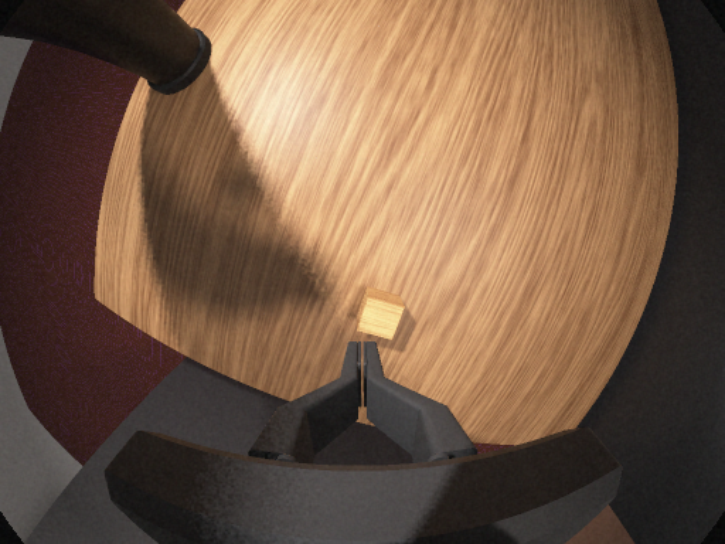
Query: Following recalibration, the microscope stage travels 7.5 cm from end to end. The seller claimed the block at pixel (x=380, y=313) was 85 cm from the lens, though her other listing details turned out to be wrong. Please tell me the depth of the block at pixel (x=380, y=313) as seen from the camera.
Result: Roughly 24.1 cm.
